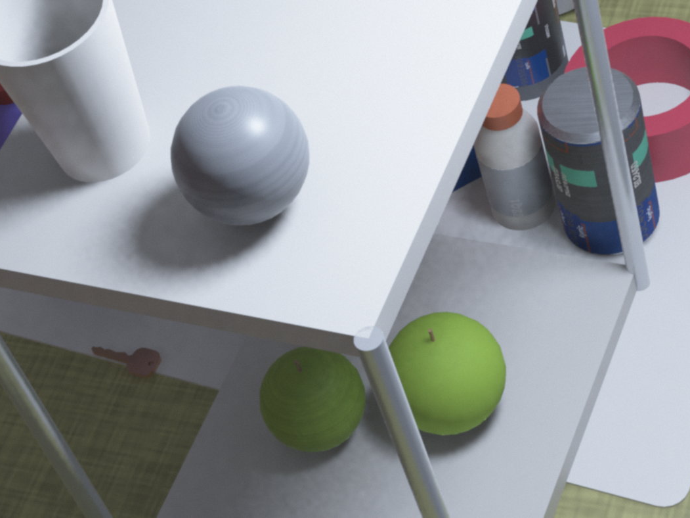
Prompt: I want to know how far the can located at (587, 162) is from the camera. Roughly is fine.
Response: about 1.24 m

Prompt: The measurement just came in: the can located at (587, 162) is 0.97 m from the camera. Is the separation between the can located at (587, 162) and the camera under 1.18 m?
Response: yes

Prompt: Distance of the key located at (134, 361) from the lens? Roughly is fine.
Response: about 1.06 m

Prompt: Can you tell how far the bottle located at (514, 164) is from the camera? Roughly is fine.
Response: about 1.01 m

